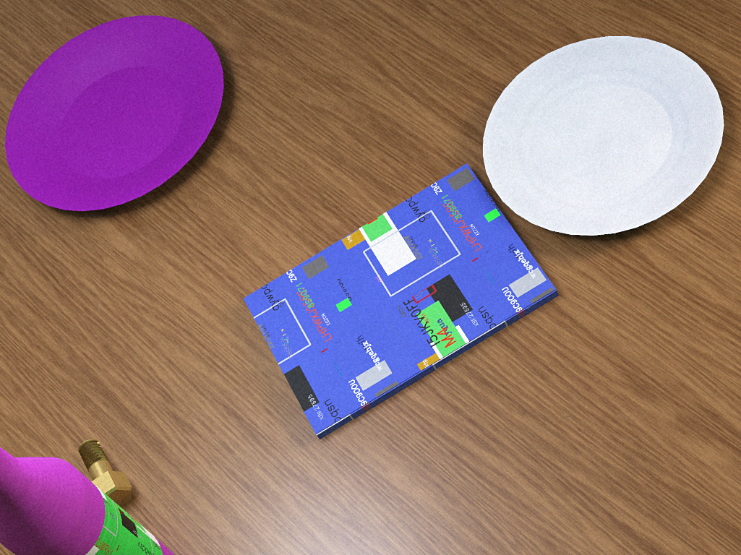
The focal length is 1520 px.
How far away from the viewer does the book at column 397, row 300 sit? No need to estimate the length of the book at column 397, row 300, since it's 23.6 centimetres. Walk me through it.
True size = 23.6 cm (from the question)
Edges: (281, 369), (513, 229)
Size in the image = sqrt((513 - 281)**2 + (369 - 229)**2) = 271 px
Distance from the camera = focal length * true size / size in the image = 1520 * 23.6 / 271 = 132.4 cm
